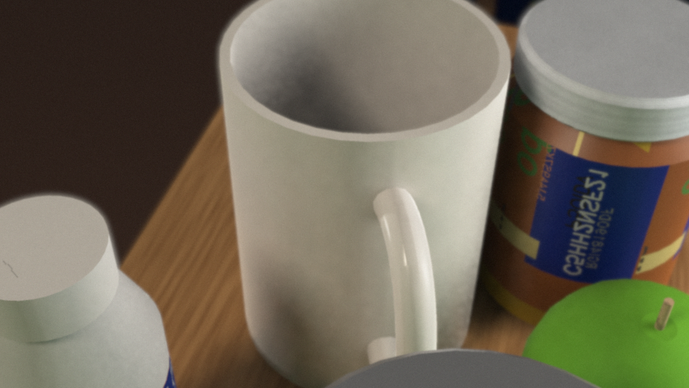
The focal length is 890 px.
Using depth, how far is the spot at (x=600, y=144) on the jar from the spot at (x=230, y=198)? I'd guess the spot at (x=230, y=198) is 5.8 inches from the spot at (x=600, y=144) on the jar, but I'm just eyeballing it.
6.2 inches.
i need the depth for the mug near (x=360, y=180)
8.7 inches.
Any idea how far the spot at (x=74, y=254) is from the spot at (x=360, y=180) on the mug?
2.8 inches.
